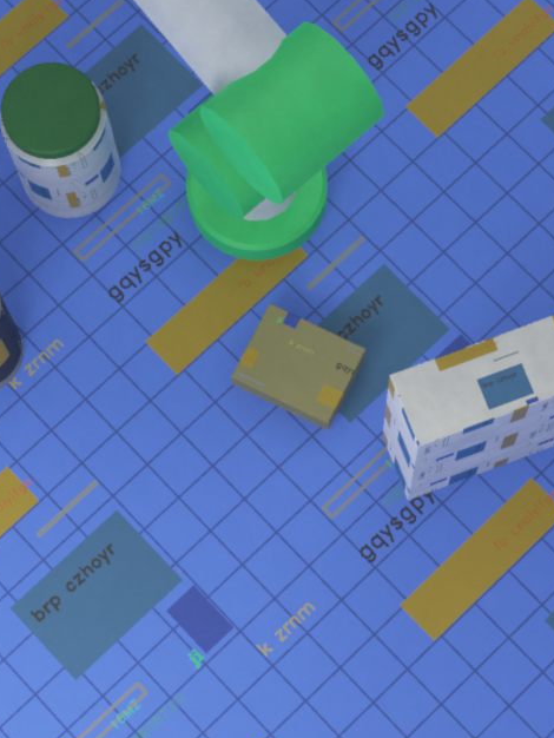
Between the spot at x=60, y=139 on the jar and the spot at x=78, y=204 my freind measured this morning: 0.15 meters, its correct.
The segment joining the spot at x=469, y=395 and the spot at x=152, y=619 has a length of 0.44 meters.
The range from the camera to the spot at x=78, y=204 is 2.26 meters.
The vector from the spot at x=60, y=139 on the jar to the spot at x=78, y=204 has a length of 0.15 meters.
